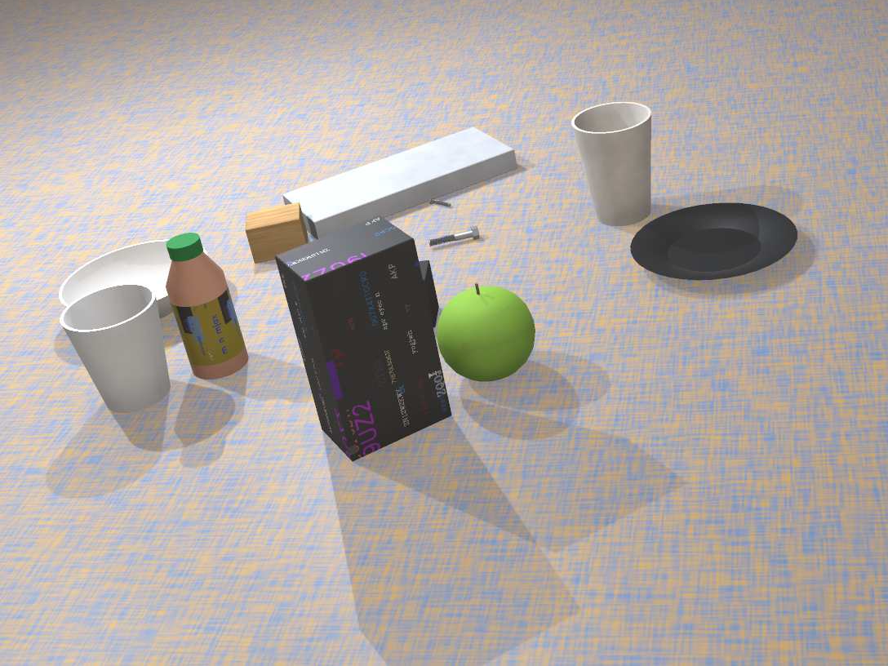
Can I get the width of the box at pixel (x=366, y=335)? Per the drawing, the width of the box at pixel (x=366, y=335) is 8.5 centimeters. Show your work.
True size: about 8.5 cm (given)
So the width is 8.5 cm.
